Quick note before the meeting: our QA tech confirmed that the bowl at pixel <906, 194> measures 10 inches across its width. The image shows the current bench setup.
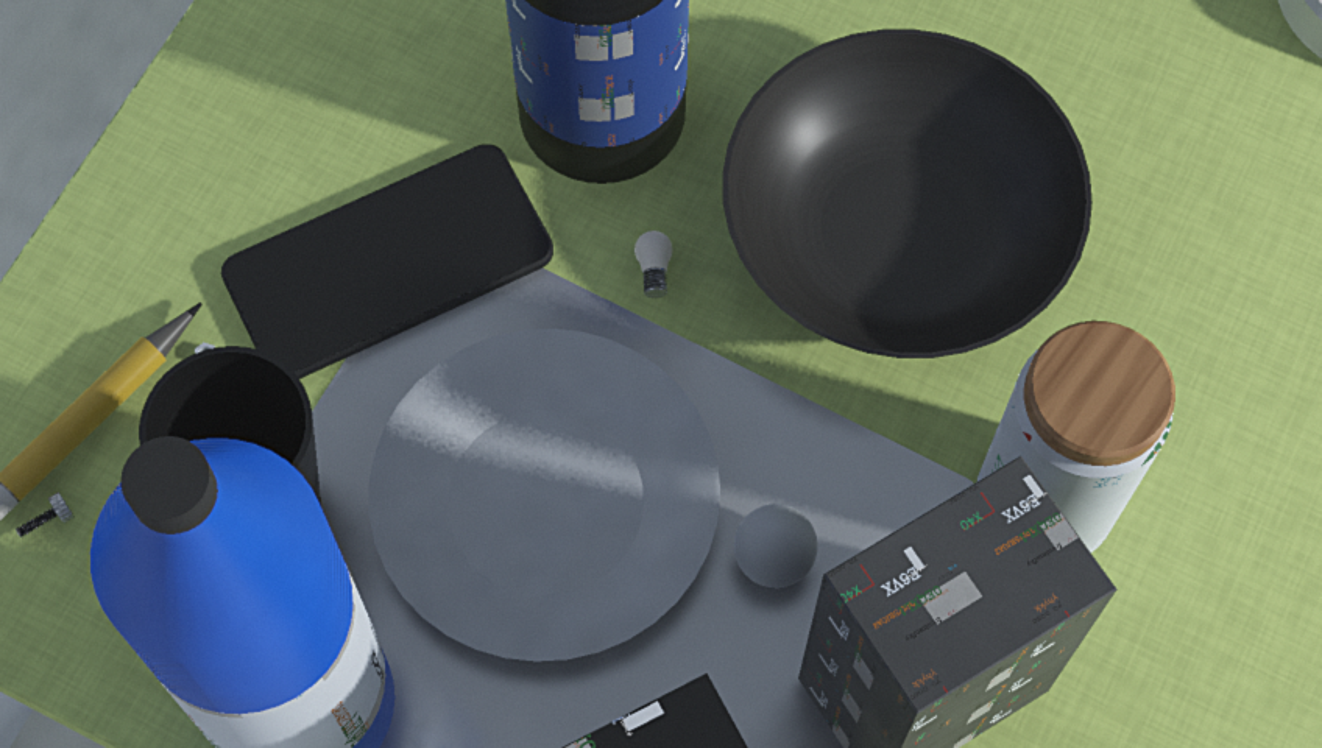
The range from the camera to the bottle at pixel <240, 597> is 43 inches.
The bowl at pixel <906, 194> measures 10 inches across.
